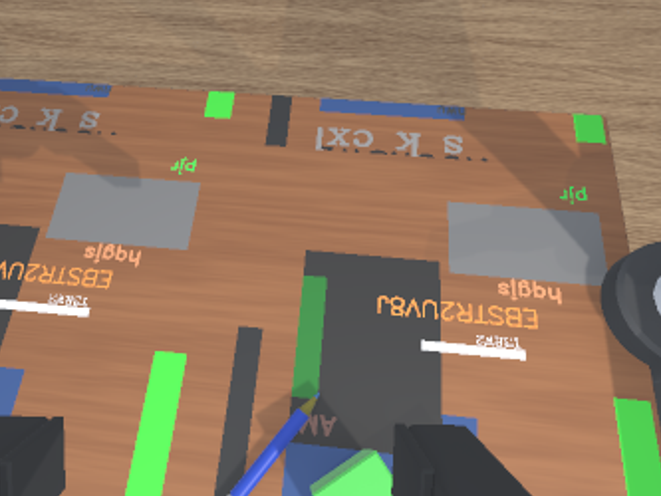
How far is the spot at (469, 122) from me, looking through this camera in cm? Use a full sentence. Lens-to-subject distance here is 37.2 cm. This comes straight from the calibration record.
In camera coordinates, the spot at (469, 122) has a depth of 37.2 cm.
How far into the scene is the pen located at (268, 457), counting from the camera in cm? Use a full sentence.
The distance from the camera to the pen located at (268, 457) is 25.3 cm.
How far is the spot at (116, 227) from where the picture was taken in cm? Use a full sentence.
Measured from the camera, the spot at (116, 227) is 31.6 cm away.
